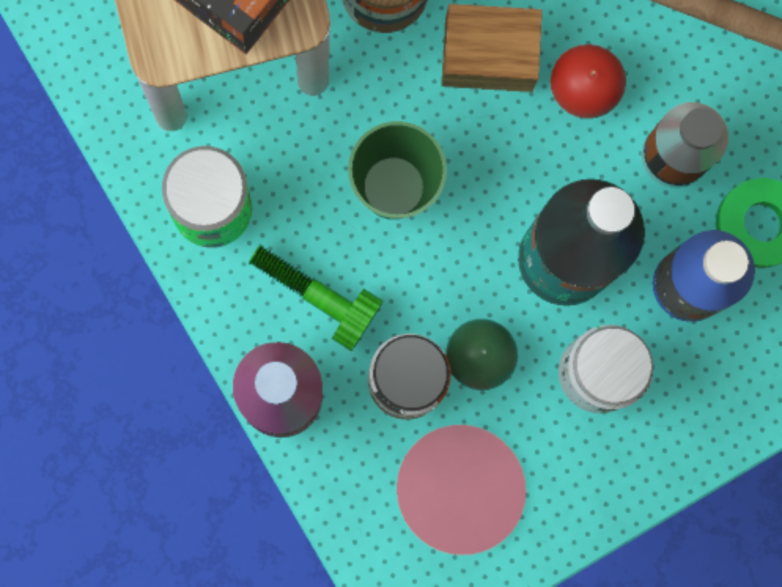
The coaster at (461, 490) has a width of 0.1 m.
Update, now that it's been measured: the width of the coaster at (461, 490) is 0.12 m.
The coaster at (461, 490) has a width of 0.12 m.
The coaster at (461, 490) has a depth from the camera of 2.13 m.
